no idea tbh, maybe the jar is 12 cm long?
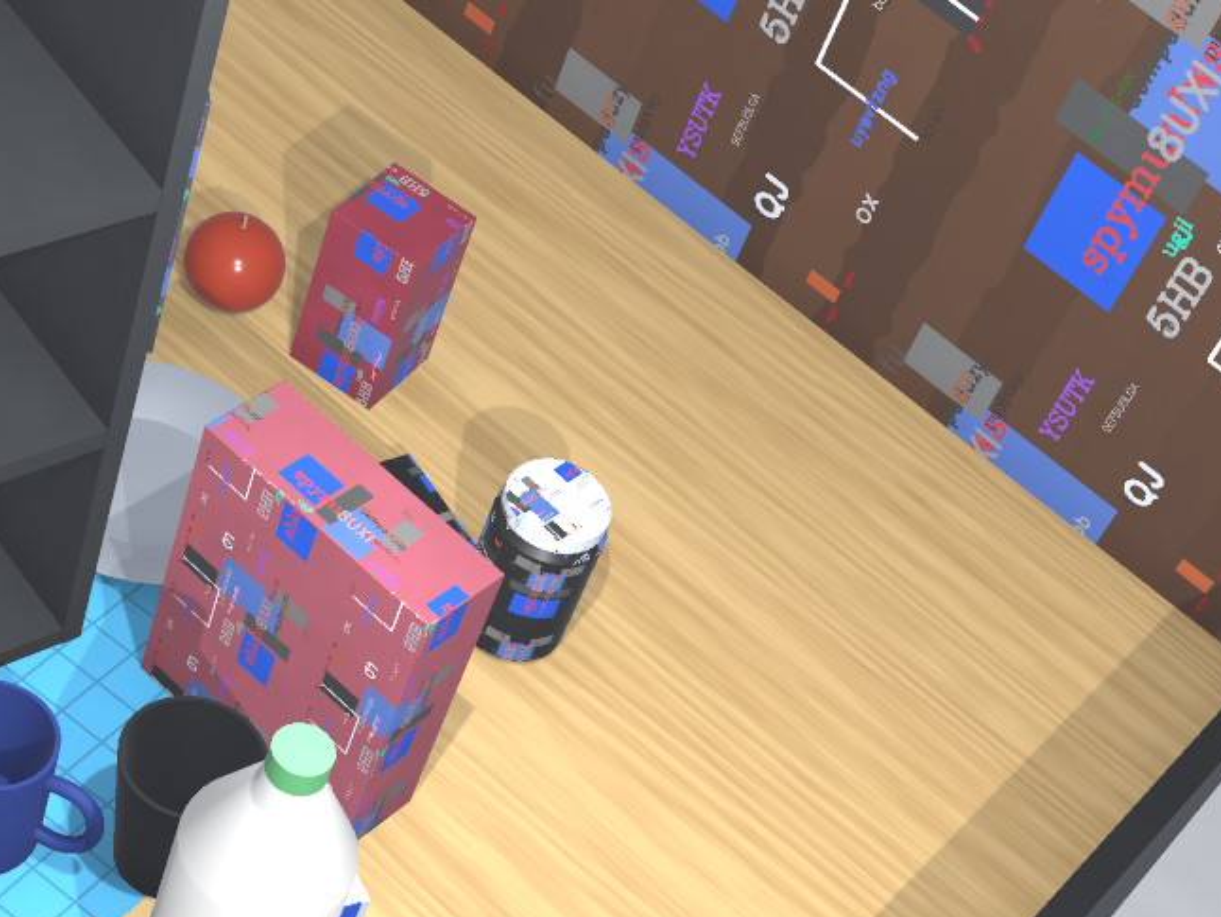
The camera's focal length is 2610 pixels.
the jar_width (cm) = 7
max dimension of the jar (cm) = 13
